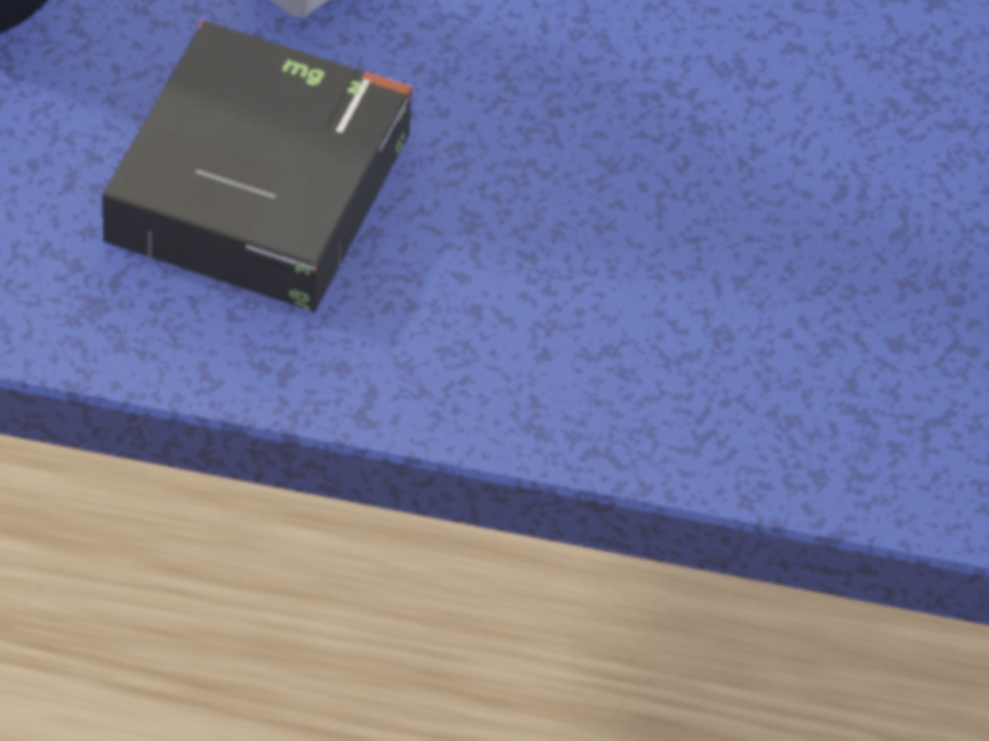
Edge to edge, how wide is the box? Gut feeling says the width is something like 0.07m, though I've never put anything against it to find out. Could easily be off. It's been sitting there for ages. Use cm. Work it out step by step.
Distance ≈ 160.1 cm
Edge pixels: (142, 125), (371, 202)
Size in pixels = √((371 − 142)² + (202 − 125)²) = 242 px
Focal length ≈ 4830 px
True size = distance × size in pixels ÷ focal length = 160.1 × 242 ÷ 4830 = 8.0 cm
